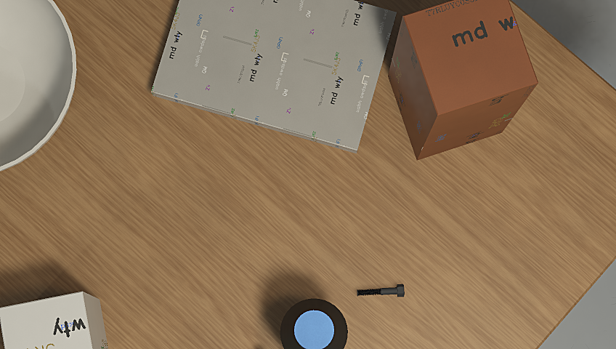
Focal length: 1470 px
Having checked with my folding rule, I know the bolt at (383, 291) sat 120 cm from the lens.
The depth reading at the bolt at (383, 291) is 120 cm.
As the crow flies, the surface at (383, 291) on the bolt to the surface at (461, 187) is 10.9 cm.
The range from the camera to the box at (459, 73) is 103.2 cm.
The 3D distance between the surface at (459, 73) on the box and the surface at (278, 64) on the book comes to 23 cm.
